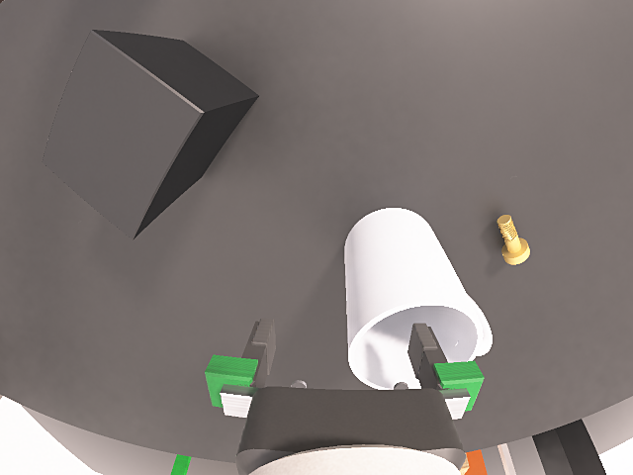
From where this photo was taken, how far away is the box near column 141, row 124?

~11 centimetres.

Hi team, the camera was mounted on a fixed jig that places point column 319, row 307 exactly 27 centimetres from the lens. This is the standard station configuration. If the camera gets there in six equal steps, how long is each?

4.5 centimetres.

